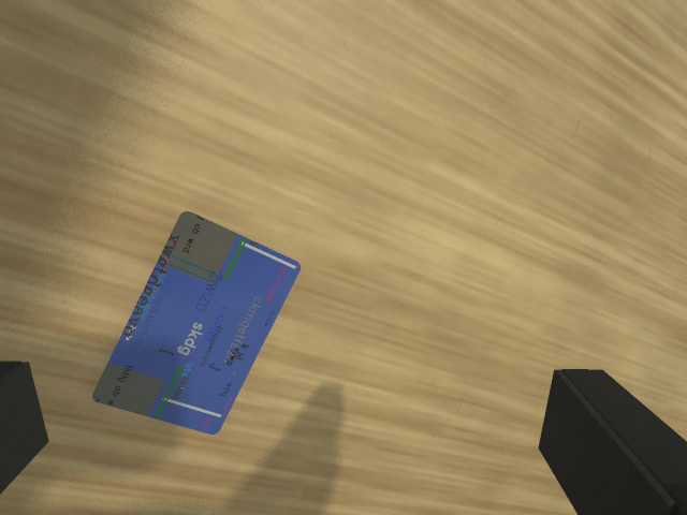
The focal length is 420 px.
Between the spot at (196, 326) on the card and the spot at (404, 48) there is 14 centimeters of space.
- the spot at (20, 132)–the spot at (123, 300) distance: 6.5 centimeters
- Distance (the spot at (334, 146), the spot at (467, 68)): 6.9 centimeters
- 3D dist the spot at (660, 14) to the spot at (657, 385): 20.5 centimeters
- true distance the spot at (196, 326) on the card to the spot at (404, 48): 14 centimeters
